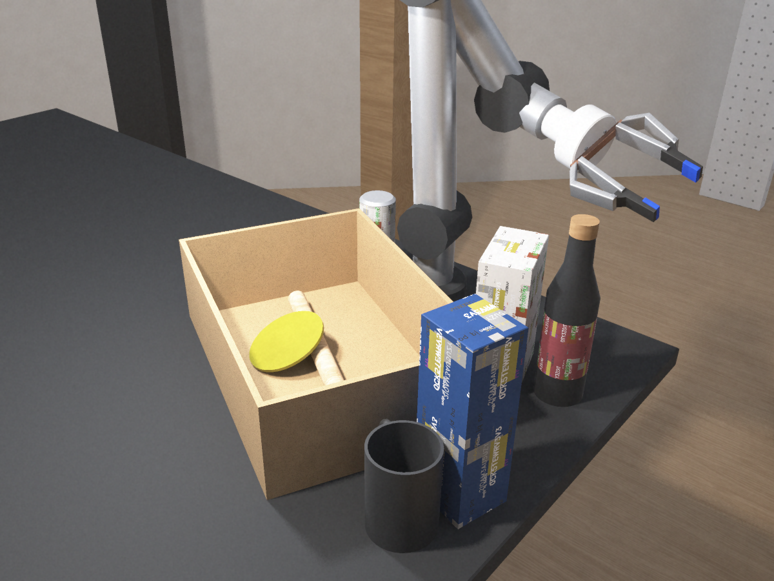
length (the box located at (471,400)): 22.7 cm.
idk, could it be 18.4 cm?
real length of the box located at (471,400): 22.7 cm.
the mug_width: 7 cm.
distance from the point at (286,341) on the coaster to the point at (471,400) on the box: 36.7 cm.
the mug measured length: 12.2 cm.
